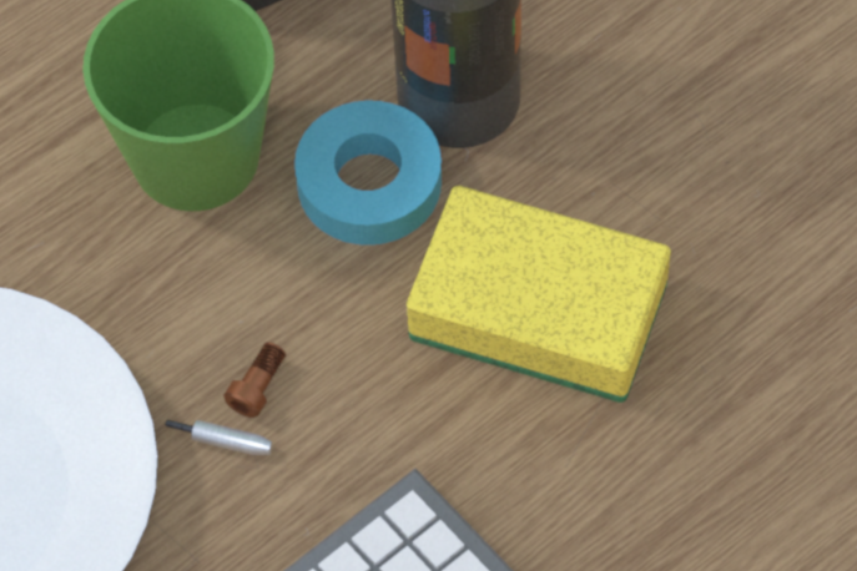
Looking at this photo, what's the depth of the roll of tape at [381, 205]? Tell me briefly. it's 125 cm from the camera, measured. The answer is 125 cm.
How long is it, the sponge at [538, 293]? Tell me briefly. 10 cm end to end.
